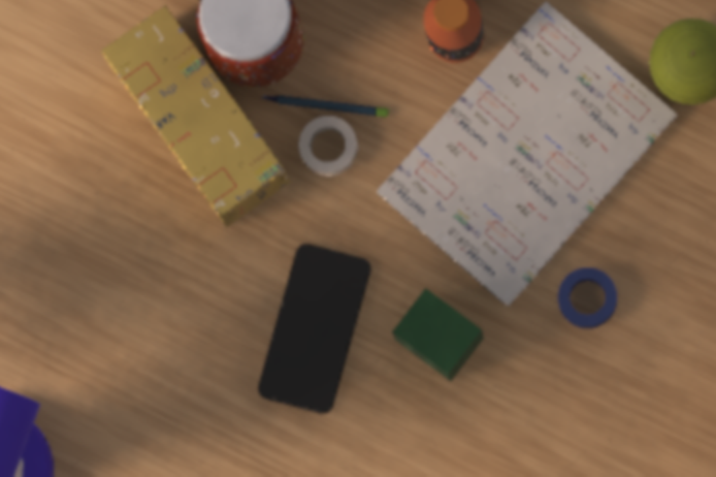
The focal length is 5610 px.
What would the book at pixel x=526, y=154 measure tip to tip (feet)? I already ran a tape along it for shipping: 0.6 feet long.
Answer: 0.6 feet
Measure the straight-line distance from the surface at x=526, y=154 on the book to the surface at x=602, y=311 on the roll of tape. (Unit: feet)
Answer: 0.4 feet
